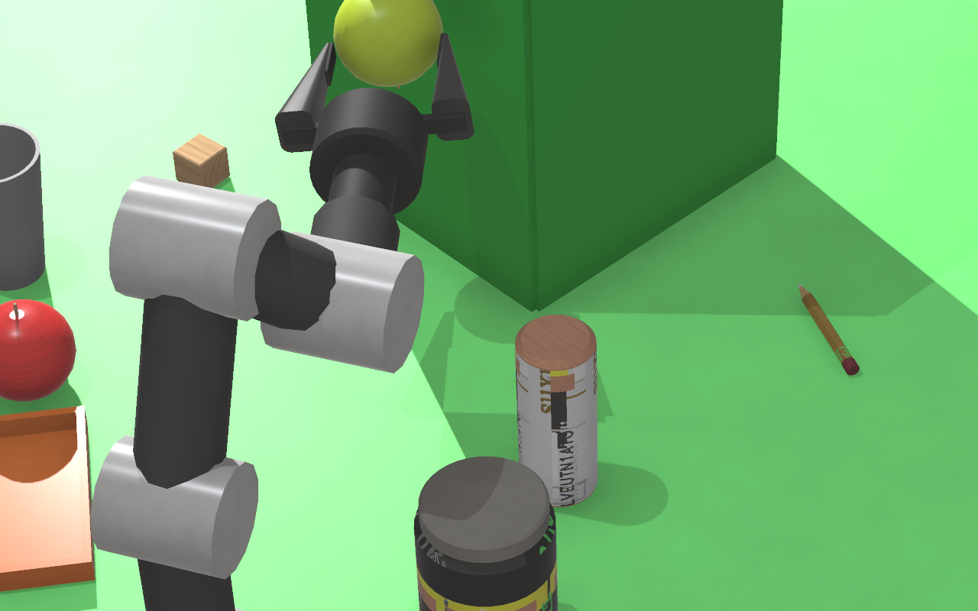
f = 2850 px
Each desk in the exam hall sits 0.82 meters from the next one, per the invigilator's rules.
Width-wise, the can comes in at 0.05 meters.
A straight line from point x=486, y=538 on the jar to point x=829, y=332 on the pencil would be 0.42 meters long.
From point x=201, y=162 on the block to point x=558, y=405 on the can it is 0.44 meters.
